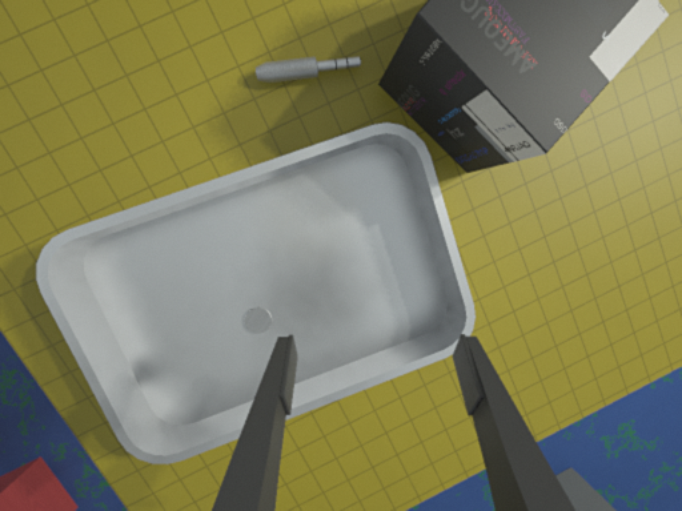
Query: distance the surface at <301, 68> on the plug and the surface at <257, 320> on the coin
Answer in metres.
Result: 0.173 meters
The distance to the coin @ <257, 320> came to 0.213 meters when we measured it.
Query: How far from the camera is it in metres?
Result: 0.213 meters
